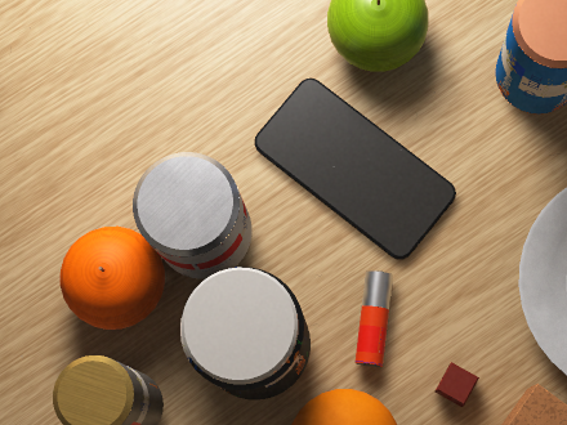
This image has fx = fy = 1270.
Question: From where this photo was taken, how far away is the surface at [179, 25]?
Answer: The depth is 102 centimetres.

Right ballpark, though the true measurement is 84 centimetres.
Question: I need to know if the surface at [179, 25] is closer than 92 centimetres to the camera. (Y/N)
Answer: Y

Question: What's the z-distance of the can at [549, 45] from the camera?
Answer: It's 72 centimetres away.

